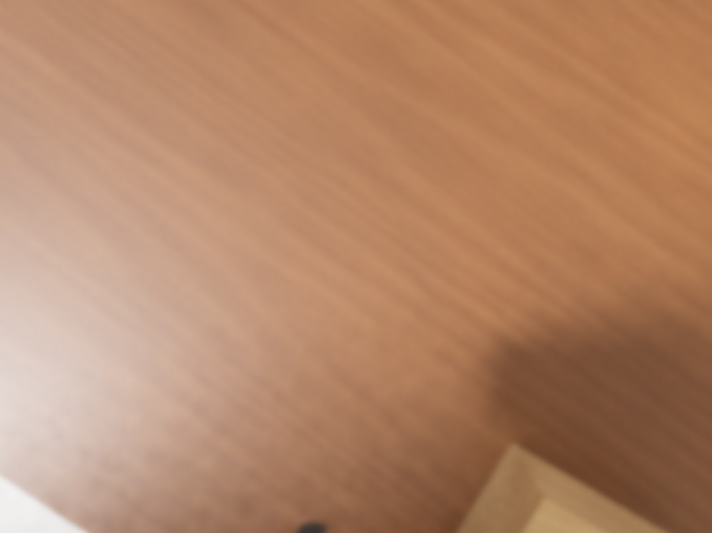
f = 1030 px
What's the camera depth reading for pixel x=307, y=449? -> about 244 mm
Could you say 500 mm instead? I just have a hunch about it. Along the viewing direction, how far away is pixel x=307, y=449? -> about 244 mm
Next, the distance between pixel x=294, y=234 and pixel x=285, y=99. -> about 31 mm
